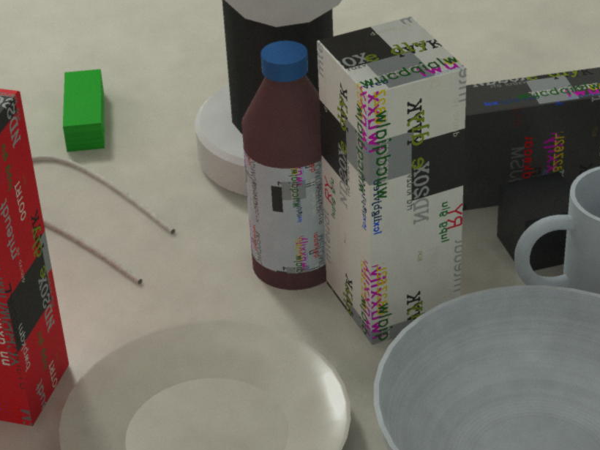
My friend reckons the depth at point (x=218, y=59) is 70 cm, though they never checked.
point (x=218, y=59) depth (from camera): 129 cm
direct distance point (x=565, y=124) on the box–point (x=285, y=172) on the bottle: 22 cm
